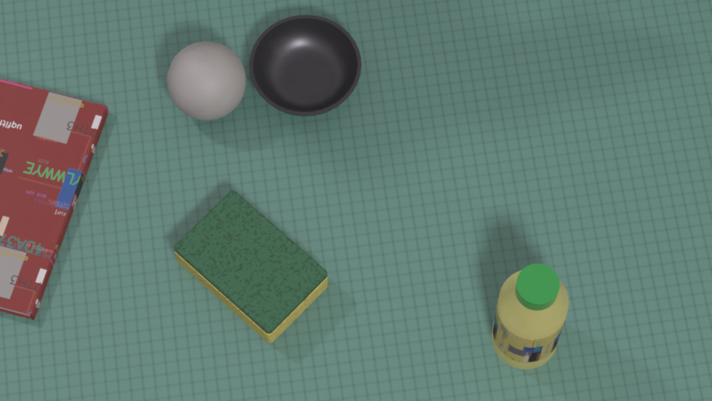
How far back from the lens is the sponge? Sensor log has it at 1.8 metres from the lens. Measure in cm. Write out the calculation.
Distance = 180.0 cm, as given
Answer: 180.0 cm
